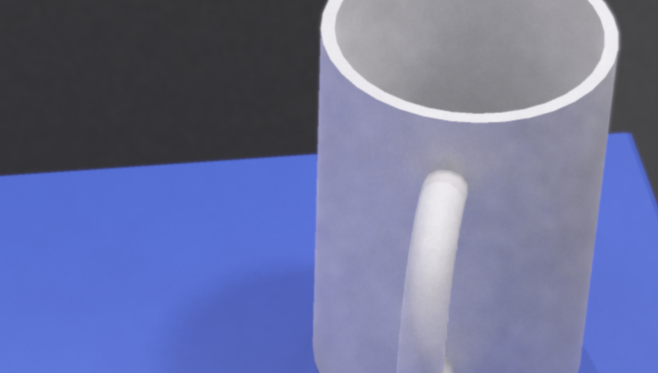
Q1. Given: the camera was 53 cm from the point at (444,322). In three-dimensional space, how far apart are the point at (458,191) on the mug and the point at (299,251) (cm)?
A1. 12

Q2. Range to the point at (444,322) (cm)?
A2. 53

